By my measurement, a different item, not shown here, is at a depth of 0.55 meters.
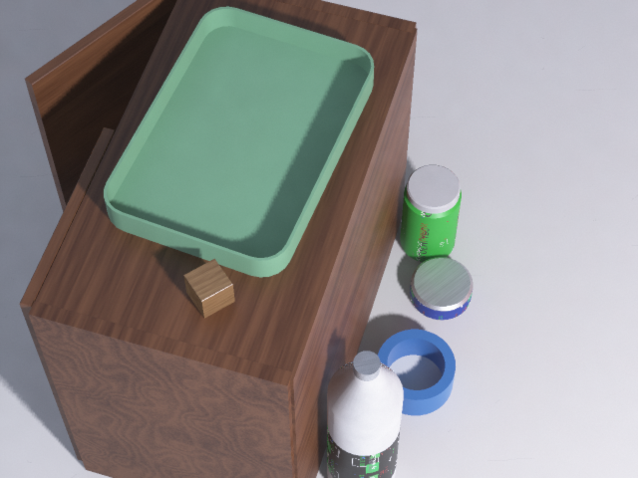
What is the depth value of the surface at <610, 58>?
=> About 2.21 meters
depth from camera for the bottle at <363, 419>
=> About 1.62 meters
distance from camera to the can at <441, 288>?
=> About 1.95 meters
